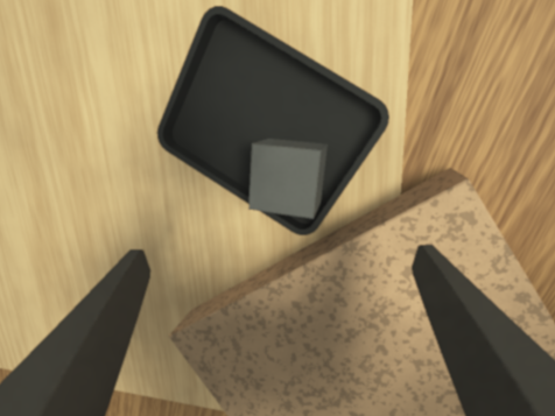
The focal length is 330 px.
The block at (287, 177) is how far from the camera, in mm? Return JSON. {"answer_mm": 156}
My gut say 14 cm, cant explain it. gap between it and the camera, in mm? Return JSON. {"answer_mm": 156}
